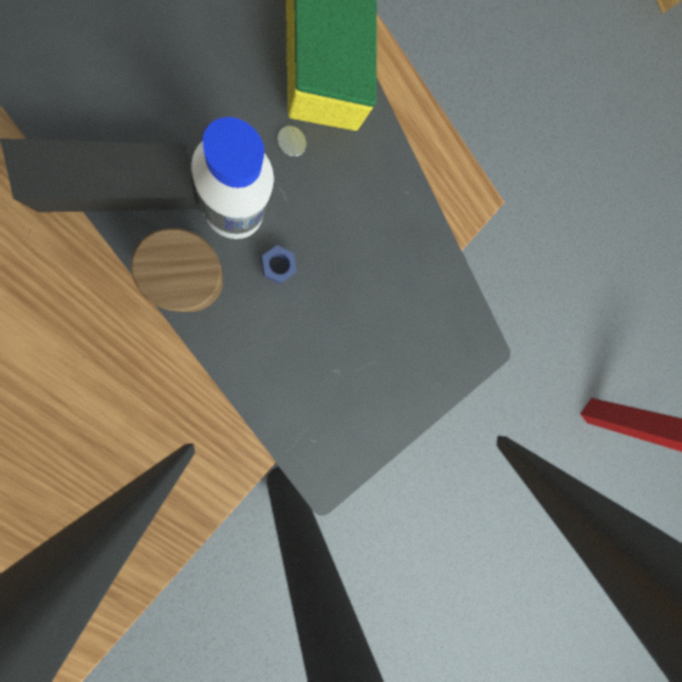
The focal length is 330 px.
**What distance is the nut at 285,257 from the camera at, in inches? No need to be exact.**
The depth is 11 inches.

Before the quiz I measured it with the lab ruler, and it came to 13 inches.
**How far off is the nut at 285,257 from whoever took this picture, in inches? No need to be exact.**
From what you told me, 13 inches.

